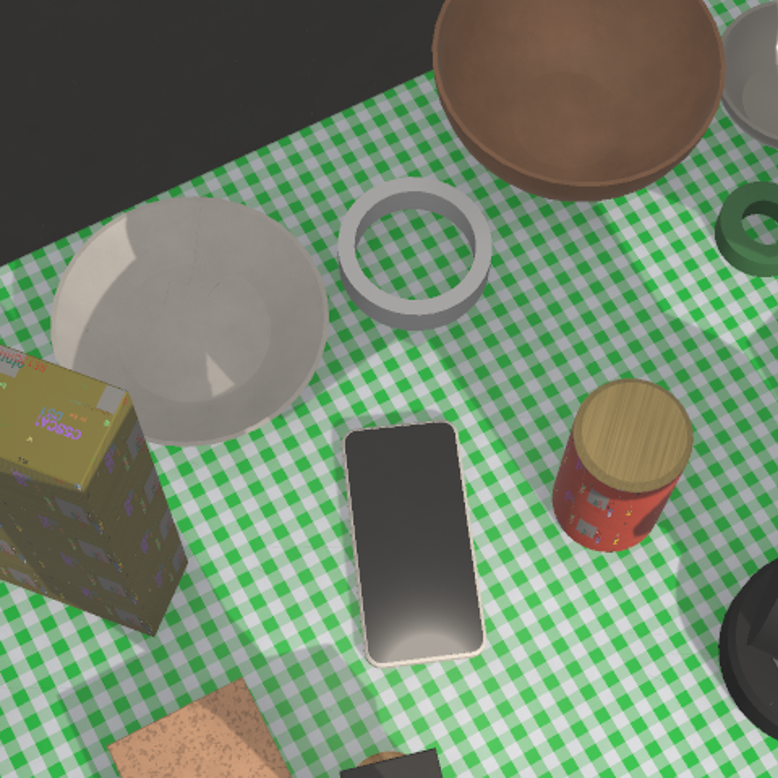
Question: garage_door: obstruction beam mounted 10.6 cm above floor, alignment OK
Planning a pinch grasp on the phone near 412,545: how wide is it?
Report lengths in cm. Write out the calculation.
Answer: Distance ≈ 99.8 cm
Opposite edges: (354, 550), (472, 537)
Apparent size = √((472 − 354)² + (550 − 537)²) = 119 px
Focal length ≈ 1690 px
Physical size = distance × apparent size ÷ focal length = 99.8 × 119 ÷ 1690 = 7.0 cm
